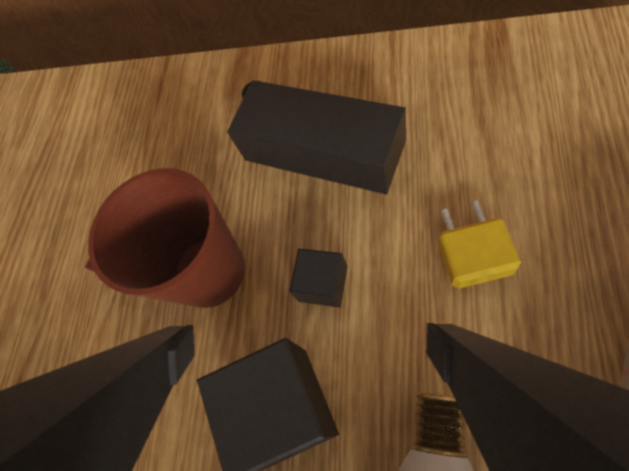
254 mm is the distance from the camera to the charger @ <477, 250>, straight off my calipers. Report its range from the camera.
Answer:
It's 254 mm.
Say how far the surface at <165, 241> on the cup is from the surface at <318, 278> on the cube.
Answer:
107 mm
